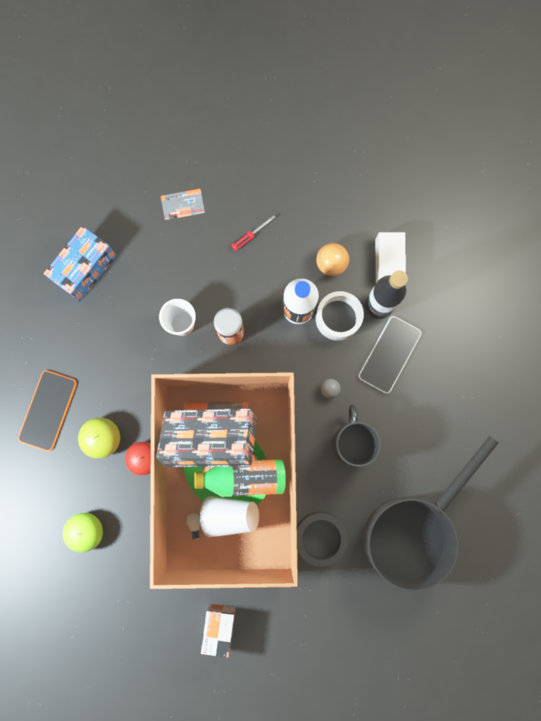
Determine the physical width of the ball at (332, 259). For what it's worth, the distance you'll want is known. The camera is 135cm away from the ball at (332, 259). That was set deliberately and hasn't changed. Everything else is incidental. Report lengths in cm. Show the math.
Distance ≈ 135.0 cm, as given
Edge pixels: (321, 270), (343, 248)
Span in the image = √((343 - 321)² + (270 - 248)²) = 31 px
Focal length ≈ 730 px
True span = distance · span in the image / focal length = 135.0 · 31 / 730 = 5.7 cm
